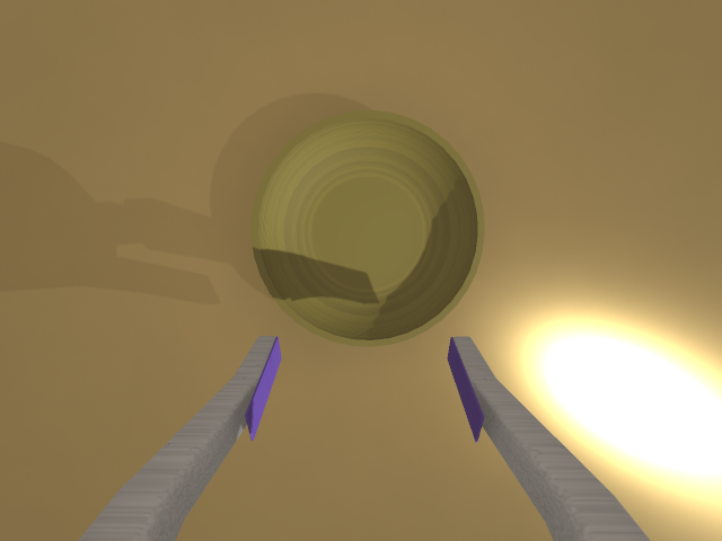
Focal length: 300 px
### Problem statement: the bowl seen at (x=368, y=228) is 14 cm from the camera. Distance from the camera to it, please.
14 cm.

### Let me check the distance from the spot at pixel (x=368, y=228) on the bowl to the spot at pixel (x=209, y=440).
9.8 cm.

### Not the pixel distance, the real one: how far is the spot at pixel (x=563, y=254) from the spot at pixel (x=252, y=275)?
15.4 cm.

